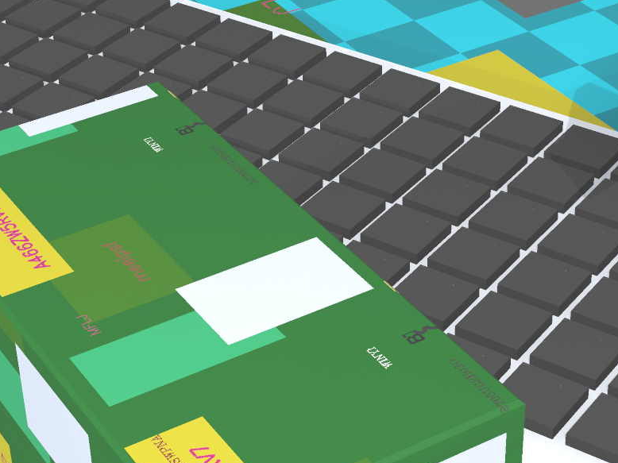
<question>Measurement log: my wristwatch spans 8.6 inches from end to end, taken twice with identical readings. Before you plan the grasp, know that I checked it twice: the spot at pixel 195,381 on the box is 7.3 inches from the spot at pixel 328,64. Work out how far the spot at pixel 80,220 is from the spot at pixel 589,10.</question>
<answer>8.9 inches</answer>
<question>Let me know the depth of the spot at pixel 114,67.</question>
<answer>16 inches</answer>
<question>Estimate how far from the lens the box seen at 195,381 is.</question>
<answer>9 inches</answer>
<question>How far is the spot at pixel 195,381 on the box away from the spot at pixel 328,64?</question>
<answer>7.3 inches</answer>
